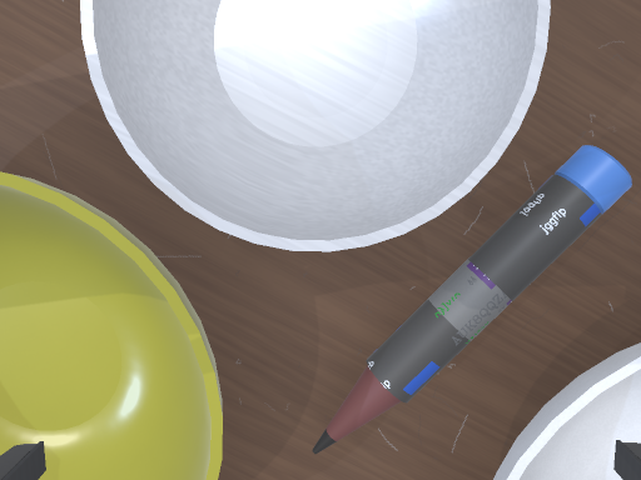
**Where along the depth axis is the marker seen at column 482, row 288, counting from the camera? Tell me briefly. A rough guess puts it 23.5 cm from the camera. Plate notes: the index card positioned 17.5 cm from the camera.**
About 17.2 cm.

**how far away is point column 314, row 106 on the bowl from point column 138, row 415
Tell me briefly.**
About 11.7 cm apart.

